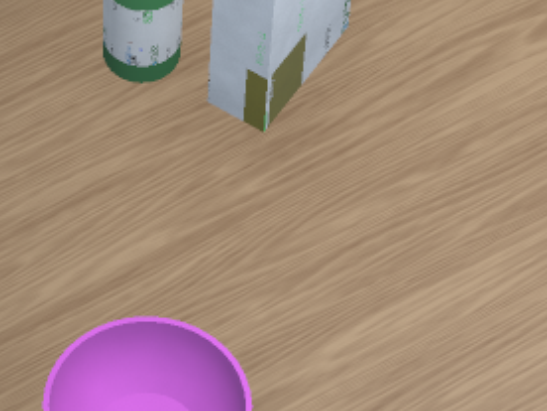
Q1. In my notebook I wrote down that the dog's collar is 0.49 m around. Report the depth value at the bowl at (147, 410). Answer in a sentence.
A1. The distance from the camera to the bowl at (147, 410) is 1.63 m.

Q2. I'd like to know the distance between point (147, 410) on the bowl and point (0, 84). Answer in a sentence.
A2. Point (147, 410) on the bowl and point (0, 84) are 0.22 m apart.

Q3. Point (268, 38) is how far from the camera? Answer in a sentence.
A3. Seen from the camera, point (268, 38) lies at a depth of 1.67 m.

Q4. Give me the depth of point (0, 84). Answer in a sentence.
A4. The camera is separated from point (0, 84) by 1.75 m.

